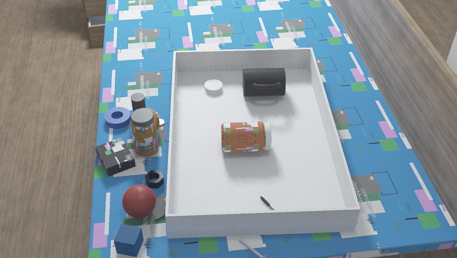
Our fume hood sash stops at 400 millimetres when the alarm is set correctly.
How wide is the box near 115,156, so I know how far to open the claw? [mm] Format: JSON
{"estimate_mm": 72}
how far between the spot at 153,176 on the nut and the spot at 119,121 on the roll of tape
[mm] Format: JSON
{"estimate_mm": 212}
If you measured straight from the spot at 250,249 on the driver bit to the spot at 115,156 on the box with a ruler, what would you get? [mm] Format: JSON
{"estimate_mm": 402}
